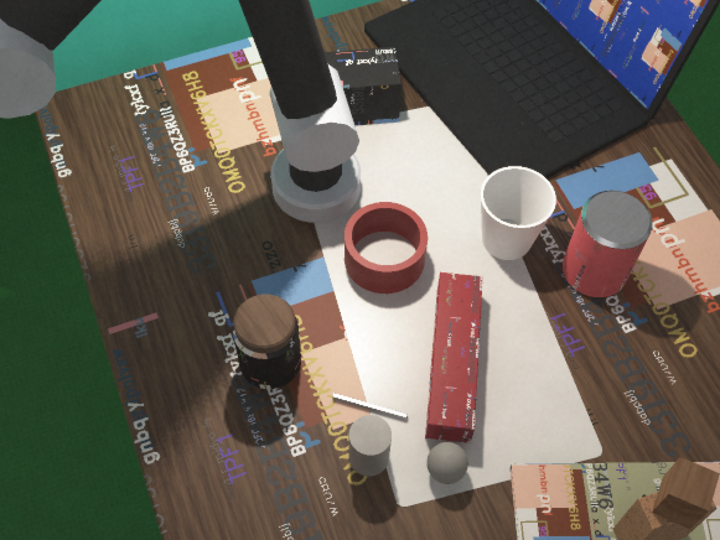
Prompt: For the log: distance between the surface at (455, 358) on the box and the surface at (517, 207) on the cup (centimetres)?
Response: about 21.7 cm

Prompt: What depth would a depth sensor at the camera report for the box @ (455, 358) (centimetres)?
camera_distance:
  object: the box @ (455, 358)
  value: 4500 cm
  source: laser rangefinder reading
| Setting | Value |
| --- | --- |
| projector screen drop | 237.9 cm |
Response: I think there's been a mix-up: it looks like 99.6 cm, not 4500 cm.

